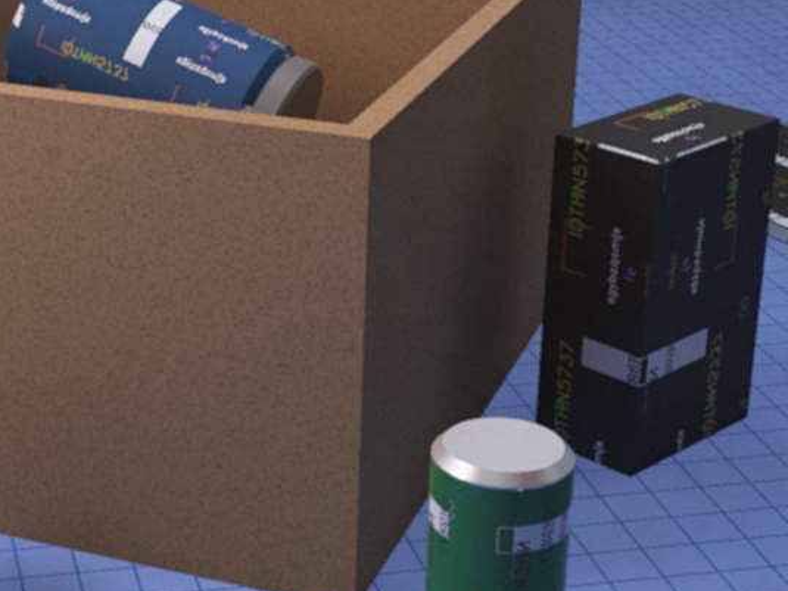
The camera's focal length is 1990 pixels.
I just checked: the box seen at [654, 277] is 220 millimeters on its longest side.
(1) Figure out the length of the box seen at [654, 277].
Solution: Using the given value, 220 millimeters.
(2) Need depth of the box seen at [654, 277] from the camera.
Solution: It's 1078 millimeters away.
